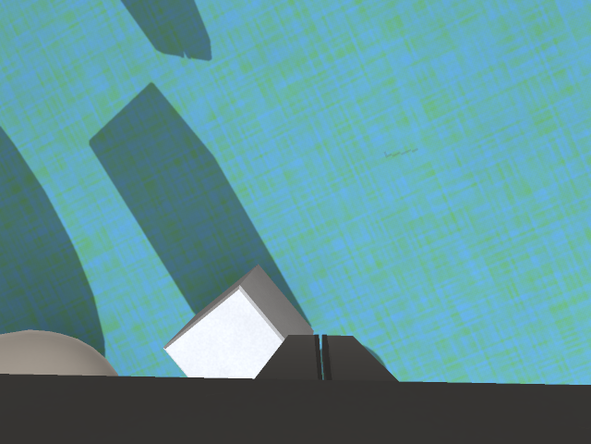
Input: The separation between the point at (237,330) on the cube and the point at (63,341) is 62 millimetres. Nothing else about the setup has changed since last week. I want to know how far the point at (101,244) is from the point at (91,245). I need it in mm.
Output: 4 millimetres
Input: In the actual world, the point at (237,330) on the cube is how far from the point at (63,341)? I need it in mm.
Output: 62 millimetres
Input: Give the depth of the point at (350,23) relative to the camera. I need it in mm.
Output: 160 millimetres
